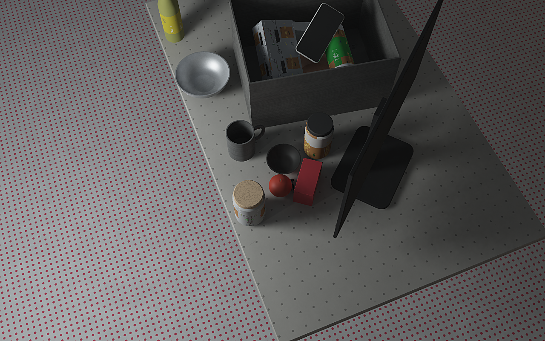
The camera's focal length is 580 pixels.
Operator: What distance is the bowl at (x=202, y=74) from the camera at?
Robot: The depth is 1.73 m.
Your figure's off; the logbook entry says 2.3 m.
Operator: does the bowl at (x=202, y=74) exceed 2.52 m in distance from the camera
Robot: No
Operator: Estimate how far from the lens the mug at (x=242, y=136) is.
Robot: It's 2.15 m away.
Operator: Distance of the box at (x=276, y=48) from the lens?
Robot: The camera is 2.04 m from the box at (x=276, y=48).
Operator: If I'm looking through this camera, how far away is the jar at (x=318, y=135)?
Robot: The depth is 1.98 m.
